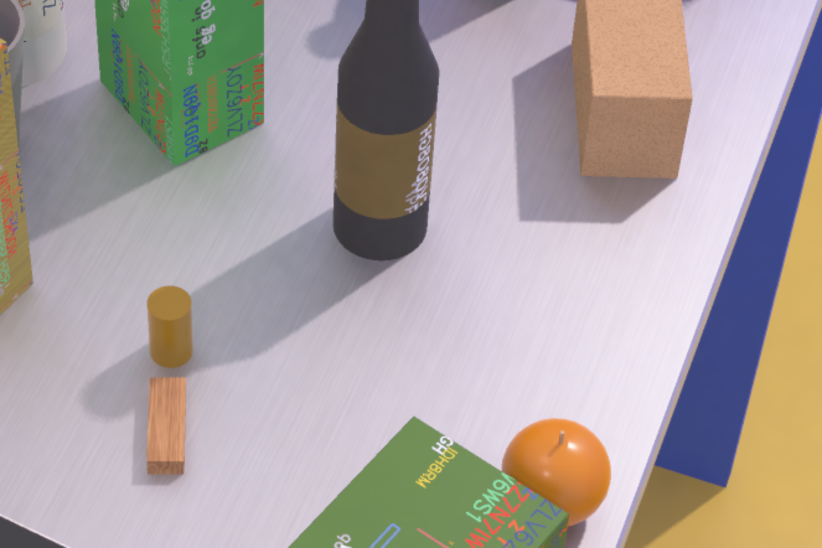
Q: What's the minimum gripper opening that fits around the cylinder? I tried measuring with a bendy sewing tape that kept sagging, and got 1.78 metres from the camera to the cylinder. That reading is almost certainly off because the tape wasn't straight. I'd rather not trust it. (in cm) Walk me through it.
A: Depth: about 145.4 cm
Edges: (148, 327), (191, 326)
Size in the image = sqrt((191 - 148)^2 + (327 - 326)^2) = 43 px
Focal length: about 2460 px
Real size = depth * size in the image / focal length = 145.4 * 43 / 2460 = 2.5 cm
